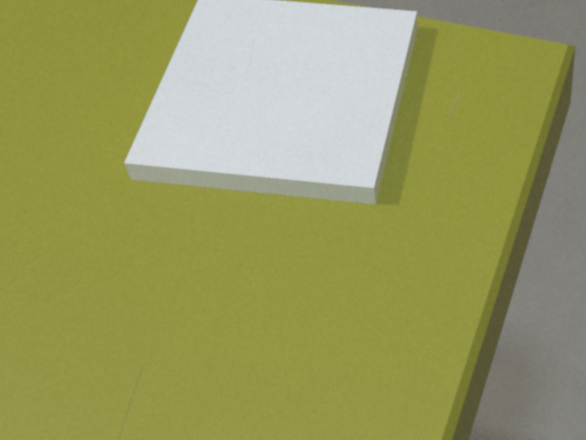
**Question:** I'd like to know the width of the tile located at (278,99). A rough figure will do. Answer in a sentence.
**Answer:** I'd say 7 centimetres.

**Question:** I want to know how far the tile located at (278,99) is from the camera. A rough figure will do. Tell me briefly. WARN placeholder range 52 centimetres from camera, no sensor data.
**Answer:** About 31 centimetres from the camera.

